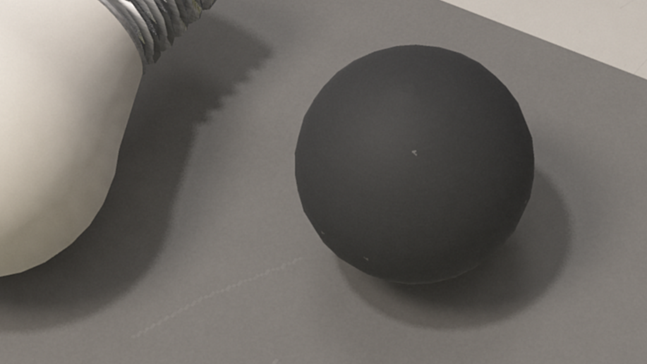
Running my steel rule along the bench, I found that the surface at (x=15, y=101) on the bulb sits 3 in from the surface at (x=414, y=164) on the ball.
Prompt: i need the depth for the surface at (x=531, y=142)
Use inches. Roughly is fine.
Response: 13 in

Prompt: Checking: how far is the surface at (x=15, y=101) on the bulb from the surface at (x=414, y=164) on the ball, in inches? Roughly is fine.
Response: 3 in

